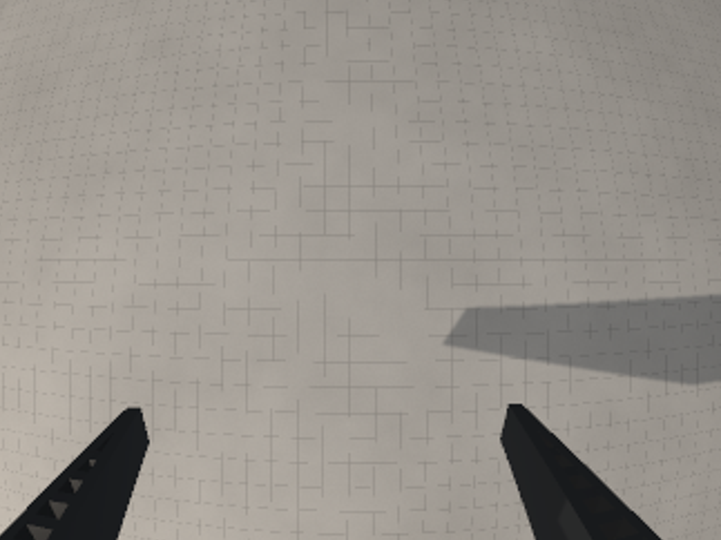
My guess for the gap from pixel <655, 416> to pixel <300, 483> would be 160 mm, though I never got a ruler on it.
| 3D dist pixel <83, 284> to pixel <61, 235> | 26 mm |
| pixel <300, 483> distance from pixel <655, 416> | 149 mm |
